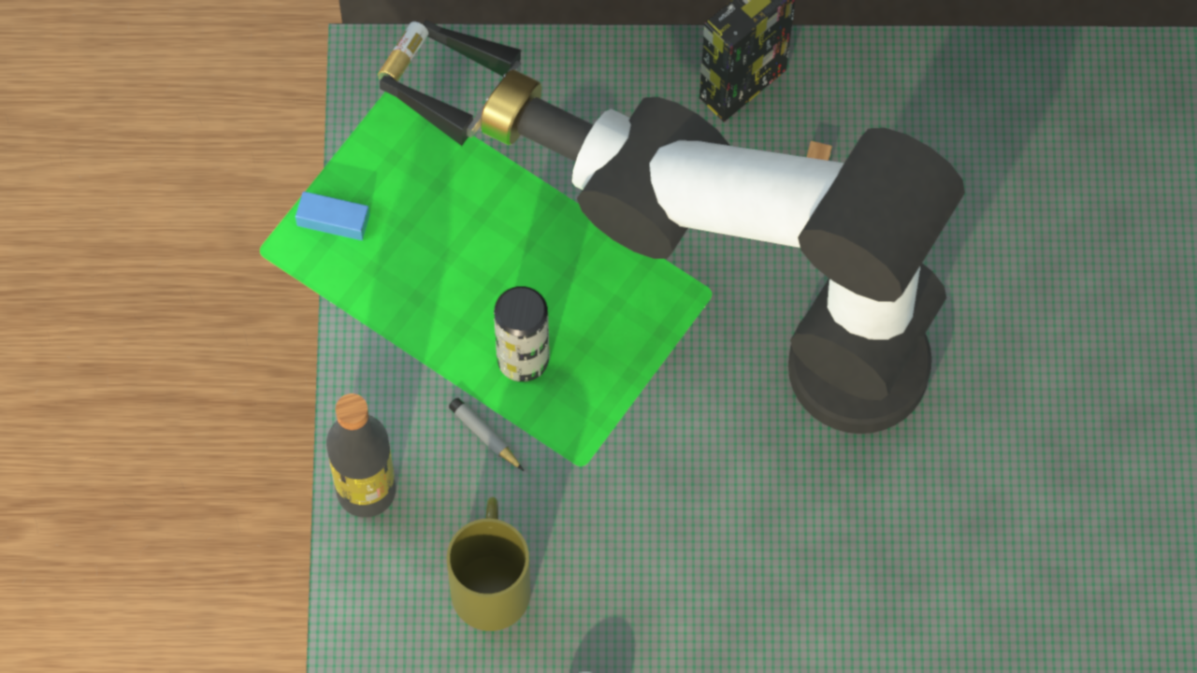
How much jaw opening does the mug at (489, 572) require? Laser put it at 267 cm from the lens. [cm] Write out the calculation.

Distance from the camera = 267.0 cm (given)
Opposite edges: (447, 565), (528, 561)
Size in pixels = √((528 − 447)² + (565 − 561)²) = 81 px
Focal length ≈ 3460 px
Actual size = distance from the camera × size in pixels / focal length = 267.0 × 81 / 3460 = 6.3 cm
